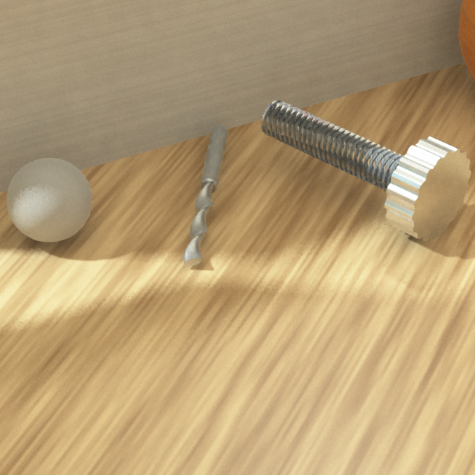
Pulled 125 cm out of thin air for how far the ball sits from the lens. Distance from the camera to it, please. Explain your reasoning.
Real size ≈ 3.1 cm
Edge pixels: (7, 200), (91, 200)
Size in pixels = 91 − 7 = 84 px
Focal length ≈ 1690 px
Depth = focal length × real size / size in pixels = 1690 × 3.1 / 84 = 62.4 cm
